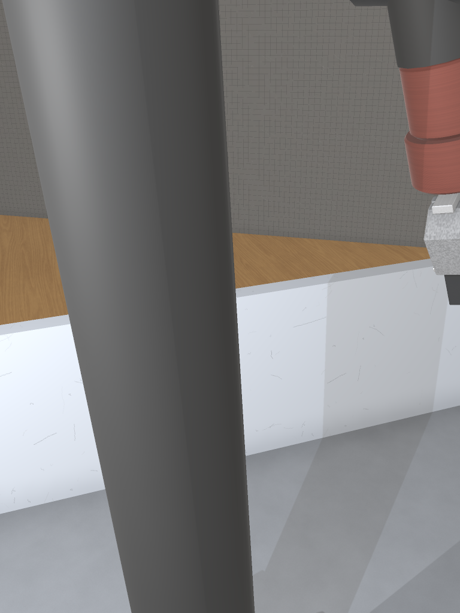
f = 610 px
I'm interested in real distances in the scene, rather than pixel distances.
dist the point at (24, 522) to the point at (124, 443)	44.5 cm
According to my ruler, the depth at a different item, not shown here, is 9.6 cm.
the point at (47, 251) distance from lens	328.5 cm
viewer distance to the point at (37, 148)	17.4 cm
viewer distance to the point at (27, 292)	281.6 cm
